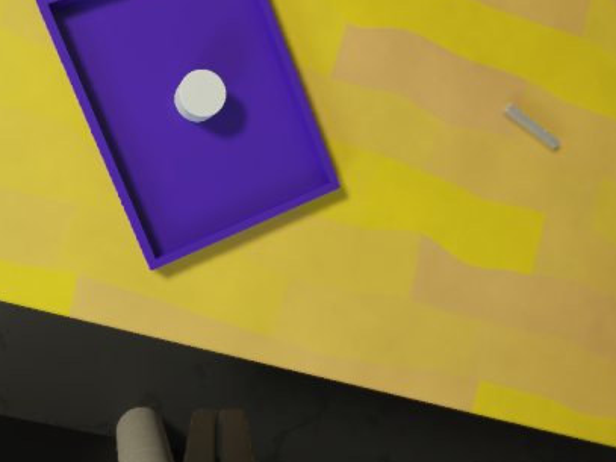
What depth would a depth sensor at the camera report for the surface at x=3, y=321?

105.9 cm.

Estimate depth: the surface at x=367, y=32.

45.3 cm.

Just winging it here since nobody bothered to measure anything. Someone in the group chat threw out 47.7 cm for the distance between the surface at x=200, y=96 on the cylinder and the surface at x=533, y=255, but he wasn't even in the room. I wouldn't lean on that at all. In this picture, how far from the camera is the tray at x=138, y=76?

39.5 cm.

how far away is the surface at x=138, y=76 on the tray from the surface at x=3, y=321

84.2 cm.

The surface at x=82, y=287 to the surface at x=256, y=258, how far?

12.2 cm.

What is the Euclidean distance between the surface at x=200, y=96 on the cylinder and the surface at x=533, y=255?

29.9 cm.

